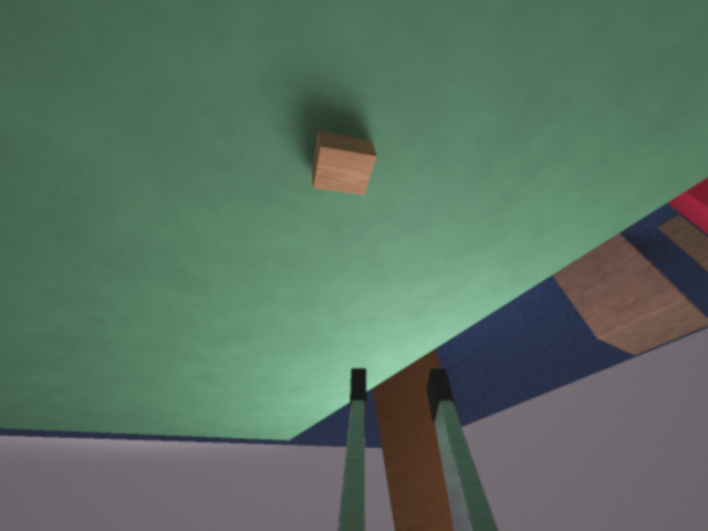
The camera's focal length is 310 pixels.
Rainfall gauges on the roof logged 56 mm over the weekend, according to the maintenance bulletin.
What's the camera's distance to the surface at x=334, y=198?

Somewhere near 362 mm.

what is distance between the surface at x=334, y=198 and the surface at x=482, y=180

Approximately 175 mm.

